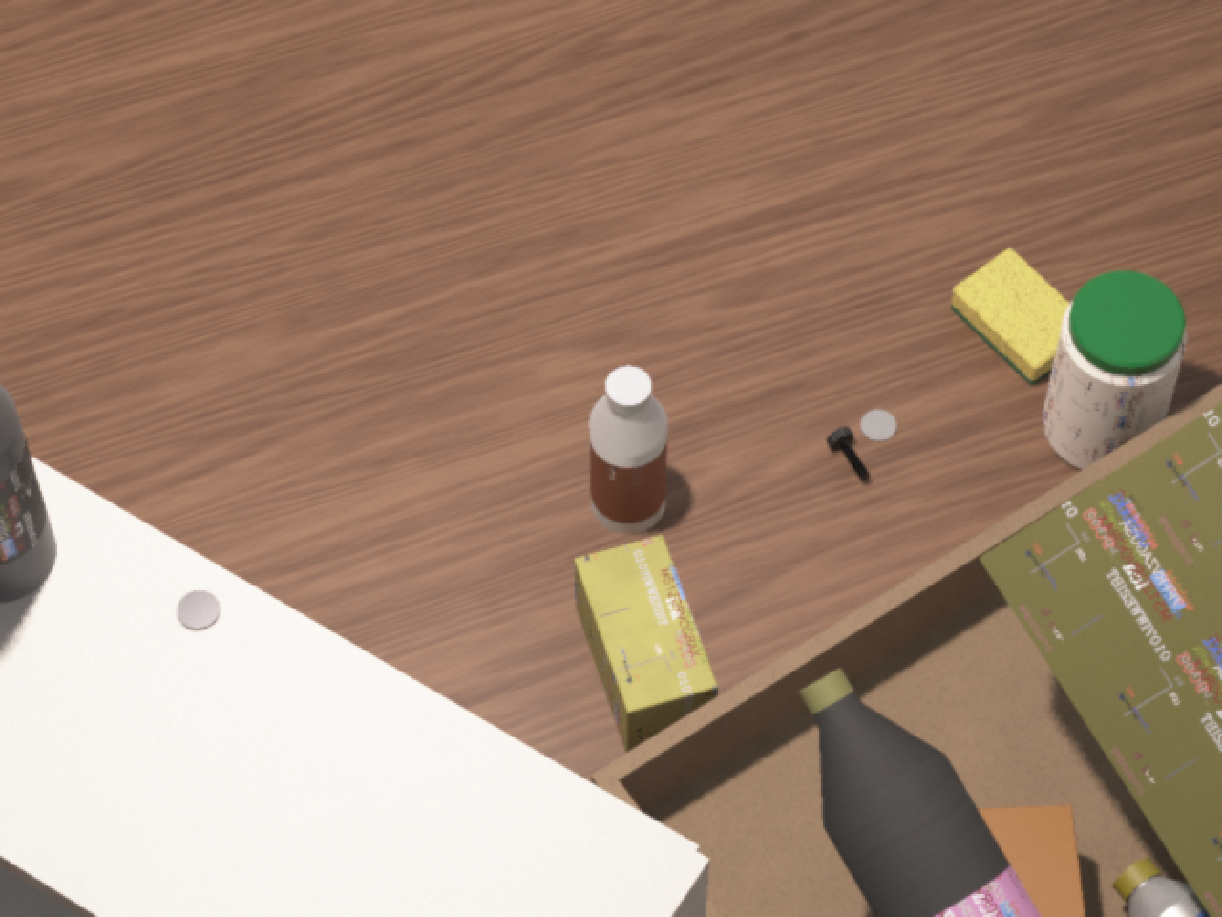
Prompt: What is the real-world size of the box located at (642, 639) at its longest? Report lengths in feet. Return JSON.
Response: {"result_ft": 0.4}

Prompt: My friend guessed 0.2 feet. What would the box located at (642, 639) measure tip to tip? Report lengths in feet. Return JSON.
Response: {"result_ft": 0.4}

